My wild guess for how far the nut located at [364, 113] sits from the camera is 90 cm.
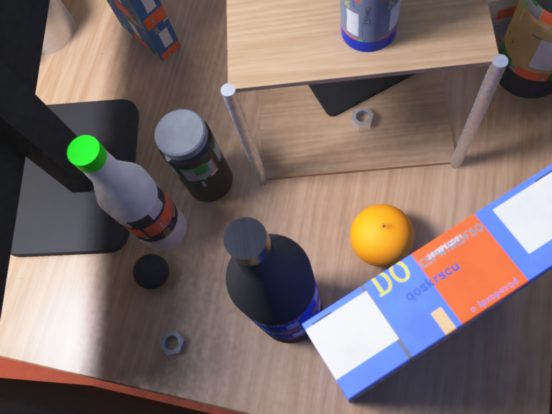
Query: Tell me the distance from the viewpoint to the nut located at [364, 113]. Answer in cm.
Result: approx. 71.8 cm
